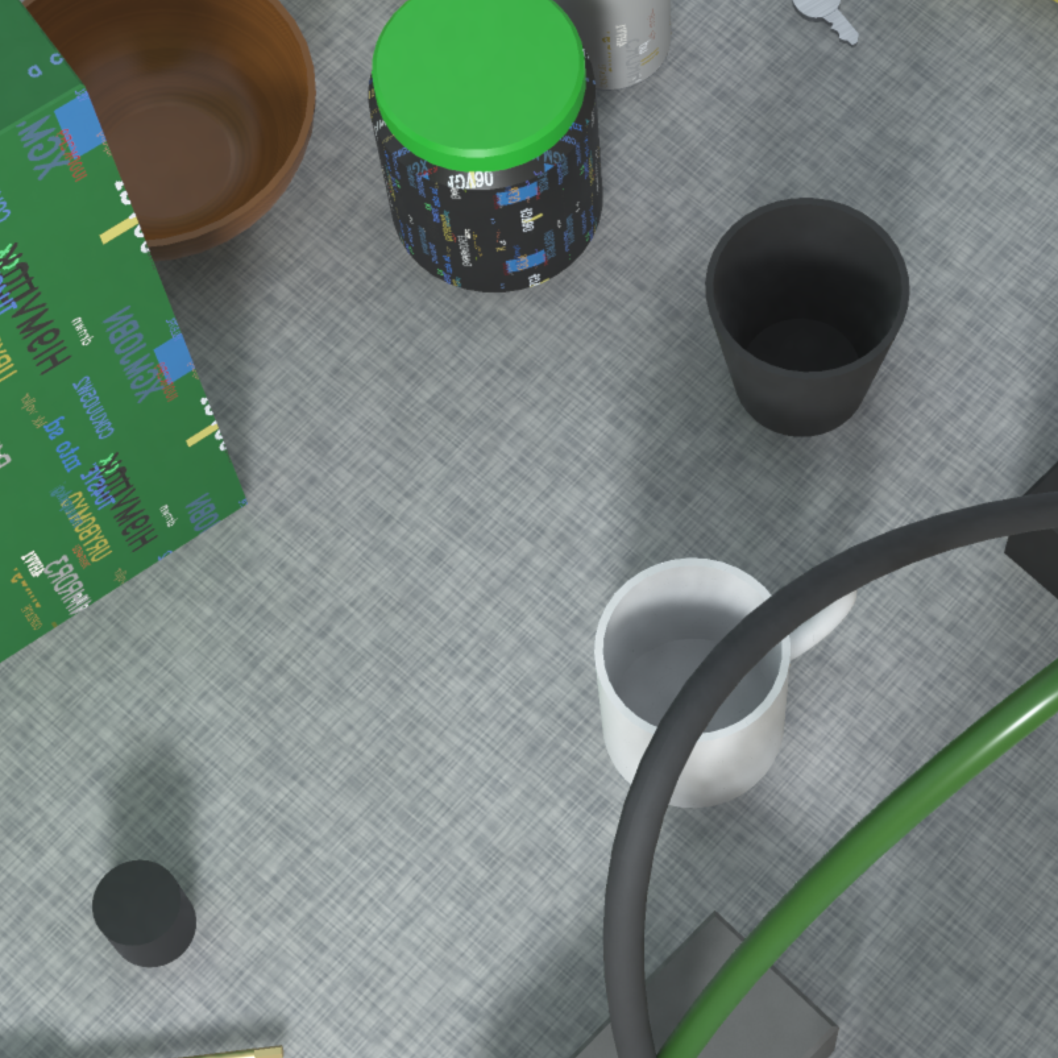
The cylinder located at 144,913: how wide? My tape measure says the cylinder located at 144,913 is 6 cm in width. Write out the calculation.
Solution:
Real size ≈ 6.0 cm (as stated)
So the width is 6.0 cm.
